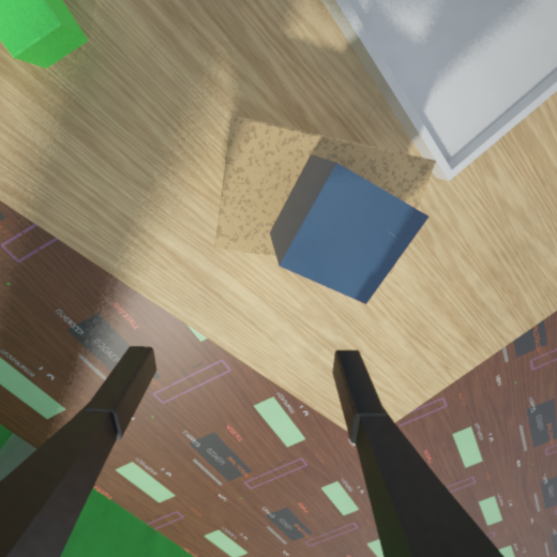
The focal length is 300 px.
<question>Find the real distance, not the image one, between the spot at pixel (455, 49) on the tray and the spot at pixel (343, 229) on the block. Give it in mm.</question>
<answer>155 mm</answer>
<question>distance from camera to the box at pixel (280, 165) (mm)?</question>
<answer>133 mm</answer>
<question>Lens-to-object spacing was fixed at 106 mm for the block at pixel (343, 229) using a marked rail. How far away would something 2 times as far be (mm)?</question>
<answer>212 mm</answer>
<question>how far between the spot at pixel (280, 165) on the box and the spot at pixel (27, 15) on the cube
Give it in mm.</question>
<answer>128 mm</answer>
